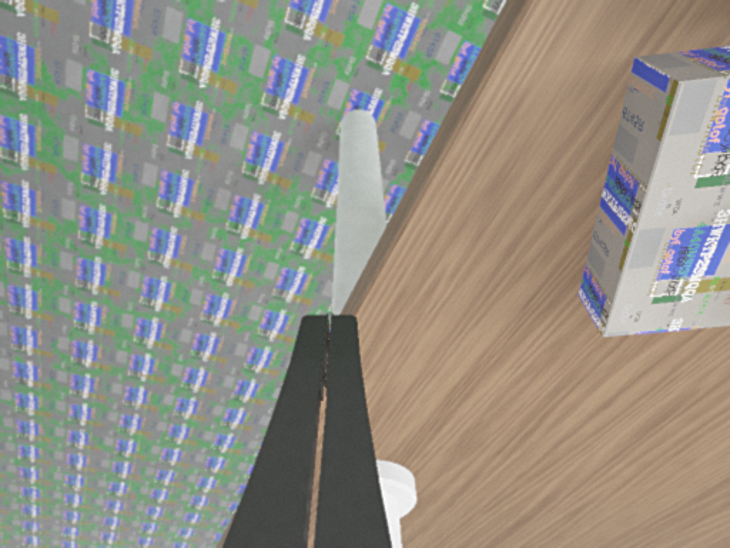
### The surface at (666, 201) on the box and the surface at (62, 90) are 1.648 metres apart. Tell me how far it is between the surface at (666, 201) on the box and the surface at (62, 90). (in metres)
1.648 metres

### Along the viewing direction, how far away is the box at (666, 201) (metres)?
0.278 metres

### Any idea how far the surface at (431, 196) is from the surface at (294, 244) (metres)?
1.48 metres

